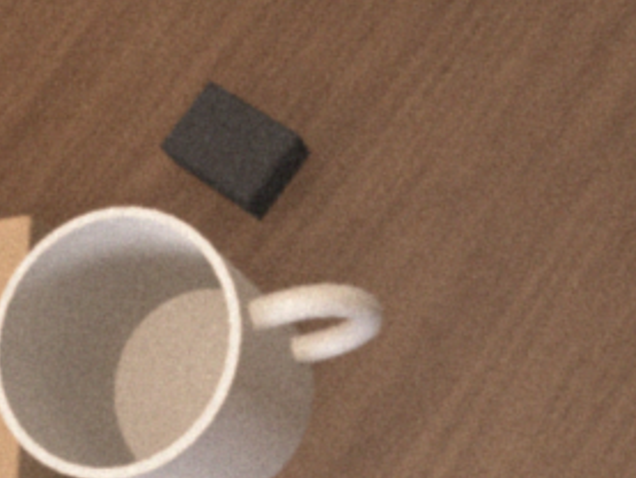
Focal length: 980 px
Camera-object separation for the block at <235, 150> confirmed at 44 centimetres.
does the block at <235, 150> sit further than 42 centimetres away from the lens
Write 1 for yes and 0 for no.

1

